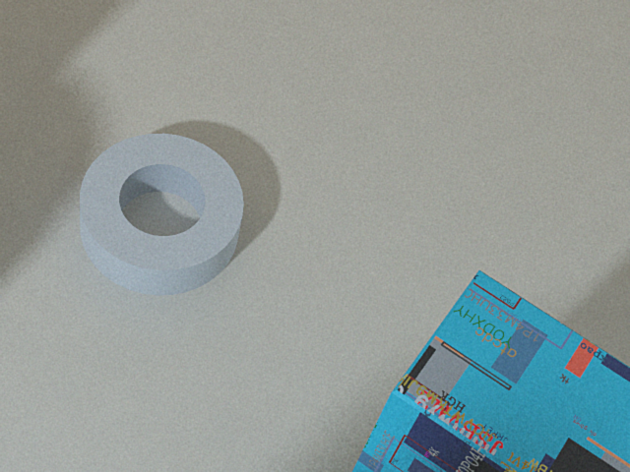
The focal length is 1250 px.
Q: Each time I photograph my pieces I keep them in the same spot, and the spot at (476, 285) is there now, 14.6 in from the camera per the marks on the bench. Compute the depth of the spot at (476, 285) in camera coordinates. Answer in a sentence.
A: No need to estimate: it's 14.6 in.
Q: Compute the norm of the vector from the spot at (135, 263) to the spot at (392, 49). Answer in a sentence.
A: I get 8.5 in.
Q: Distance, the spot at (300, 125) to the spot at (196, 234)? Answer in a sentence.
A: It comes to 4.2 in.
